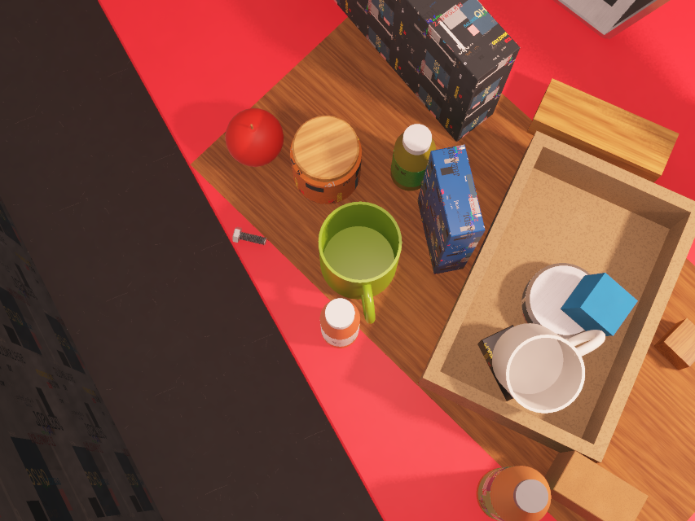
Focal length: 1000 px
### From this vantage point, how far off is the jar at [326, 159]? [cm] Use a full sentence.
The depth of the jar at [326, 159] is 107.1 cm.

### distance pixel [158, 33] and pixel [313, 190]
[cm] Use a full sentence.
The 3D distance between pixel [158, 33] and pixel [313, 190] comes to 28.9 cm.

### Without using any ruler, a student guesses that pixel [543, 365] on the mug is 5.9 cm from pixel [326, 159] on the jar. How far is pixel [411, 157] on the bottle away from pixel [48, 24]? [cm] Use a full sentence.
A straight line from pixel [411, 157] on the bottle to pixel [48, 24] would be 111.9 cm long.

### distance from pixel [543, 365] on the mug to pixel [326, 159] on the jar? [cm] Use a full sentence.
In the real scene, pixel [543, 365] on the mug and pixel [326, 159] on the jar are separated by 31.9 cm, point to point.

